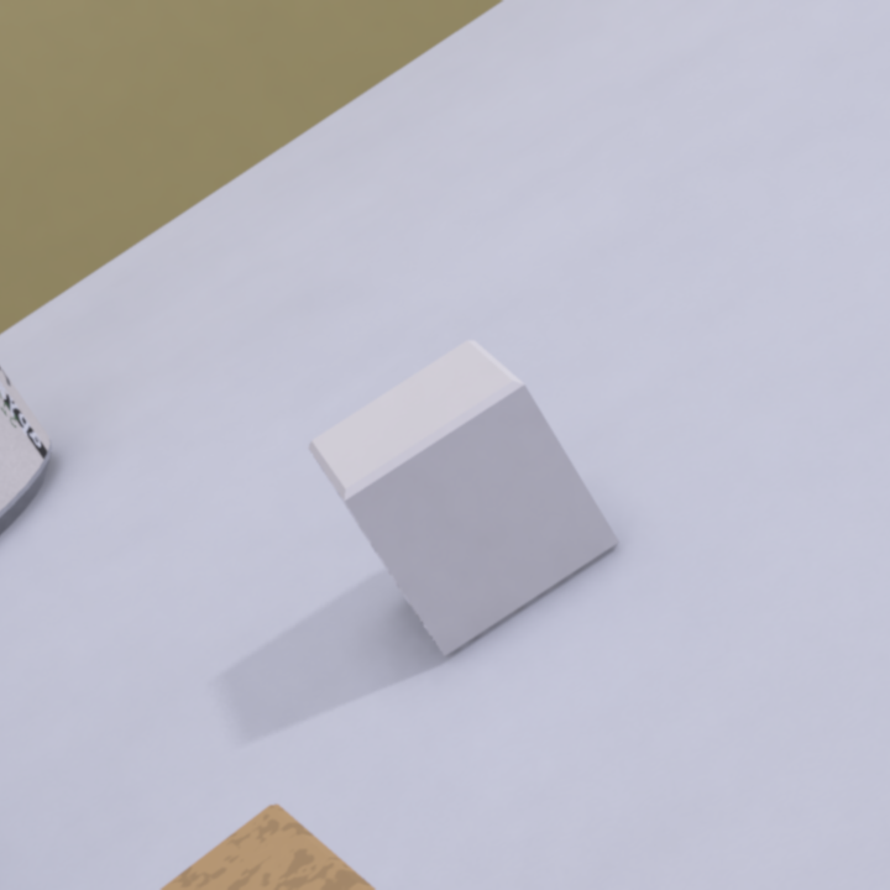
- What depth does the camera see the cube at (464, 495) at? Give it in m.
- The camera is separated from the cube at (464, 495) by 0.322 metres.
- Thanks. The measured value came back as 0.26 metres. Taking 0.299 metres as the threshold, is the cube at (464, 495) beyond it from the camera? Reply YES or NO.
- NO.
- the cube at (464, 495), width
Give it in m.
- The width across the cube at (464, 495) works out to 0.023 metres.
